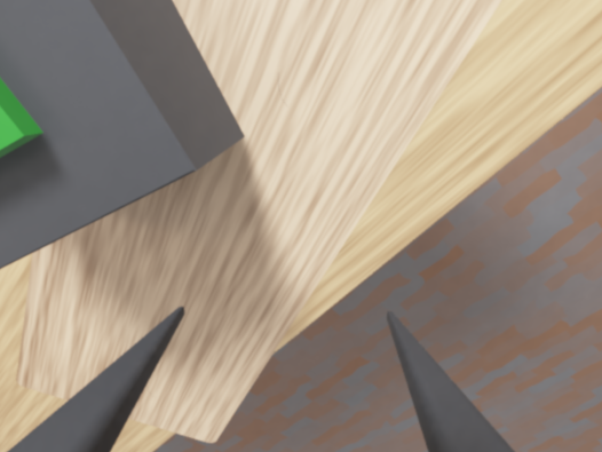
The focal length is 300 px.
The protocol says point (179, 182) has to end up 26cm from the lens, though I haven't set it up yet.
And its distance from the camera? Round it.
about 22cm
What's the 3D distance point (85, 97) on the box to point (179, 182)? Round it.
about 11cm
